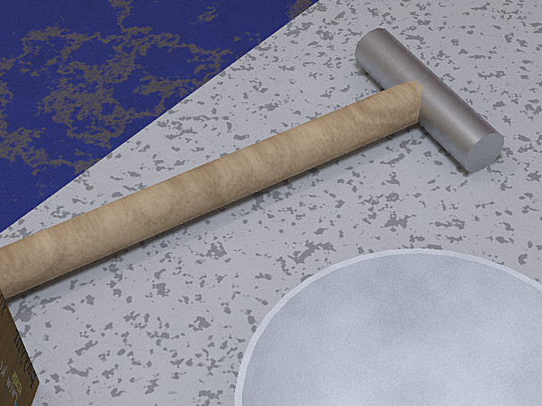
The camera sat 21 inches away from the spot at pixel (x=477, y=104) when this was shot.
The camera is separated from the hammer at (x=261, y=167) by 18.7 inches.
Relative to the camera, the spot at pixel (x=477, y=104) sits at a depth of 21 inches.
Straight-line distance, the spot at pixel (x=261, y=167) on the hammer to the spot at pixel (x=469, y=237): 4.4 inches.
